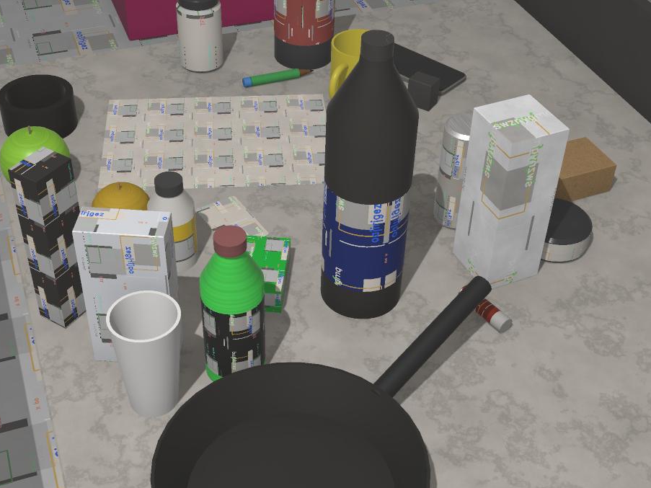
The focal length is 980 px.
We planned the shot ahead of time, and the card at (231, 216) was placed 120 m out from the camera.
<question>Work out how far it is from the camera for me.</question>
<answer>Roughly 117.5 centimeters. The 120 m figure must have the wrong number or unit.</answer>
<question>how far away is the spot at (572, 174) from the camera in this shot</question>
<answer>Around 118.9 centimeters.</answer>
